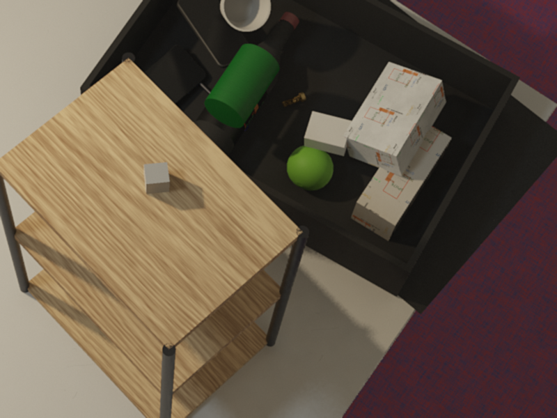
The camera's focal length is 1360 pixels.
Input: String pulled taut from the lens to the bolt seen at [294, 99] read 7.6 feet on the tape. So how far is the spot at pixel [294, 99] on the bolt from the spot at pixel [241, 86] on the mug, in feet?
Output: 0.7 feet
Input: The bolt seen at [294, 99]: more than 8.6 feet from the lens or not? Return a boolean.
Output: false
